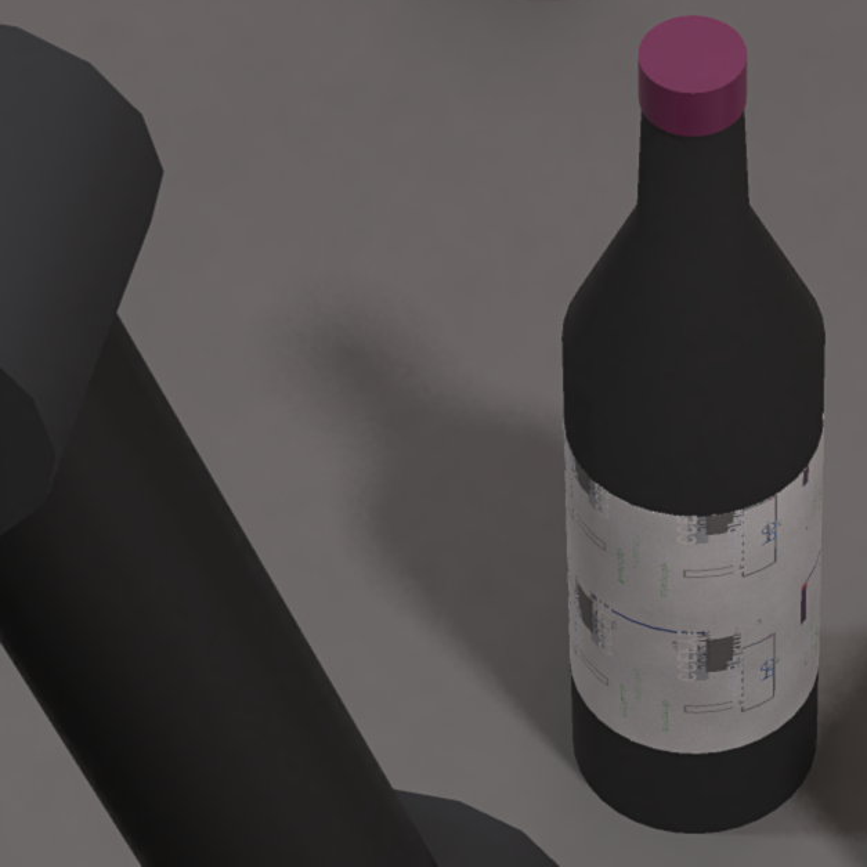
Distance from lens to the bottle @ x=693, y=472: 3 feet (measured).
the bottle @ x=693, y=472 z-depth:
3 feet
